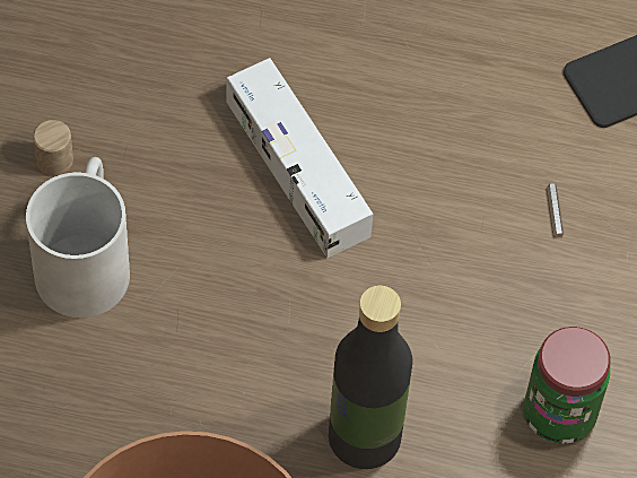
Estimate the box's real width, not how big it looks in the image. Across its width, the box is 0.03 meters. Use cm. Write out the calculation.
Real size = 3.0 cm (your figure)
Answer: 3.0 cm
